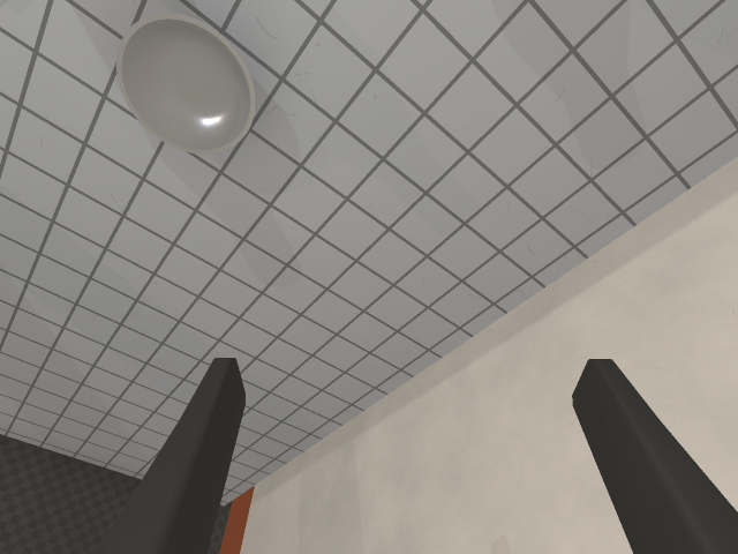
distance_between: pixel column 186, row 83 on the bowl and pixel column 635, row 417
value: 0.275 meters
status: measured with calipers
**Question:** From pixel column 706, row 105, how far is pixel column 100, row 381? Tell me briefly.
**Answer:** 0.556 meters

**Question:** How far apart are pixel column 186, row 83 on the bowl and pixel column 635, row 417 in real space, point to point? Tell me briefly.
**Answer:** It comes to 0.275 meters.

